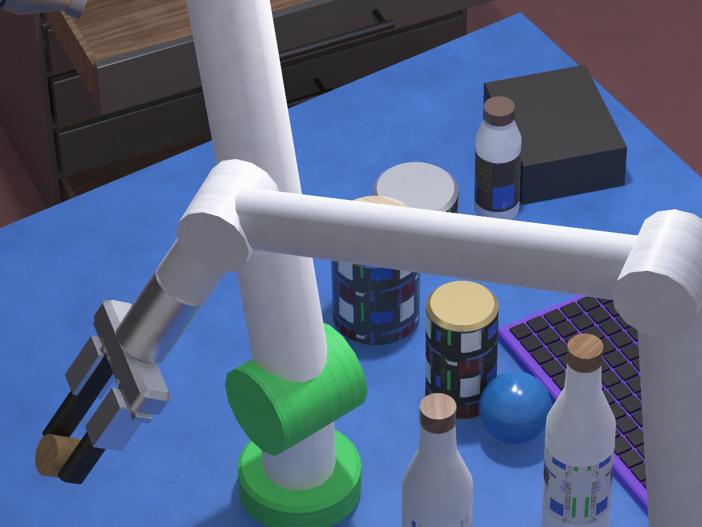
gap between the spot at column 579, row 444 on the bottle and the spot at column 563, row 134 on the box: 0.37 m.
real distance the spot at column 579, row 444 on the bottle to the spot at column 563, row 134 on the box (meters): 0.37
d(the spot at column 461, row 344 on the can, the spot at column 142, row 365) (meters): 0.35
